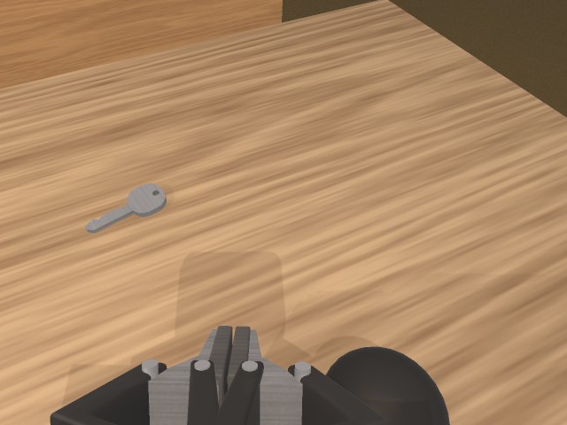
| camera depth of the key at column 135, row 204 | 0.197 meters |
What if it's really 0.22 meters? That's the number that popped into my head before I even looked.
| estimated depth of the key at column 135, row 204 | 0.197 meters |
